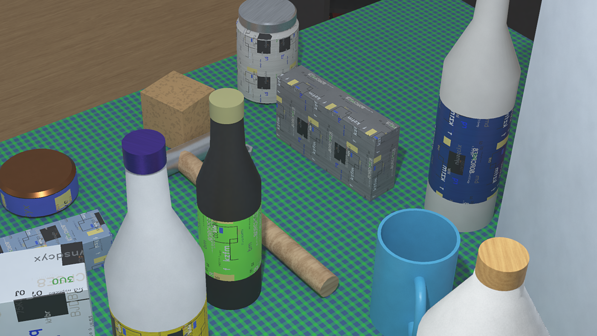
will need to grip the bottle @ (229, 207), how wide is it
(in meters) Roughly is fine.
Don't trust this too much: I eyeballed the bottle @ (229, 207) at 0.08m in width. 0.06
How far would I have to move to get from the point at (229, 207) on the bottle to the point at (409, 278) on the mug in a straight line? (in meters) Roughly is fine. 0.17
